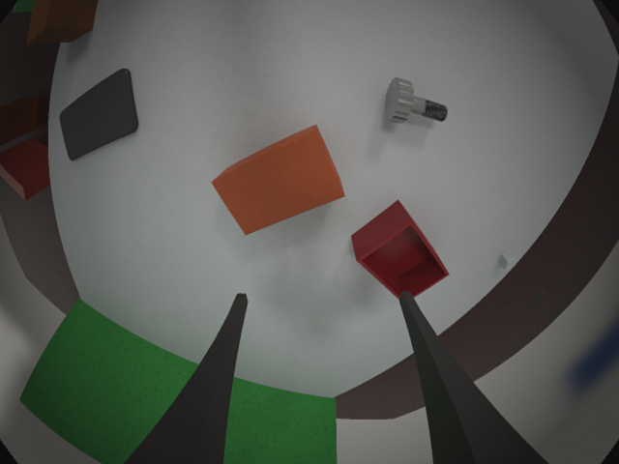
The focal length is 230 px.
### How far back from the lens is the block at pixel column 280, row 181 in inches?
6.9

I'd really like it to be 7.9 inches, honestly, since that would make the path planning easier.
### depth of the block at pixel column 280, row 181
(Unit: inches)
6.9

